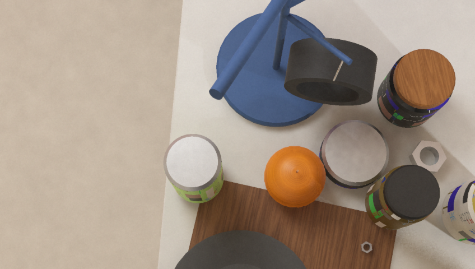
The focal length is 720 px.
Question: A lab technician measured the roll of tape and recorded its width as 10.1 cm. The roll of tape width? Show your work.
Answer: Actual span ≈ 10.1 cm (from the question)
There's nothing to calculate: the width is 10.1 cm.
